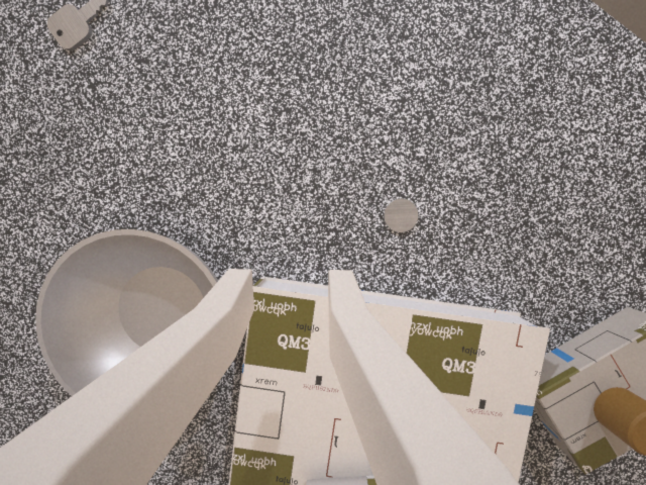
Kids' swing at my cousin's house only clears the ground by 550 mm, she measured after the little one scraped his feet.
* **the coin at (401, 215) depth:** 203 mm
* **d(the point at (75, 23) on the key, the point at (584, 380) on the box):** 369 mm
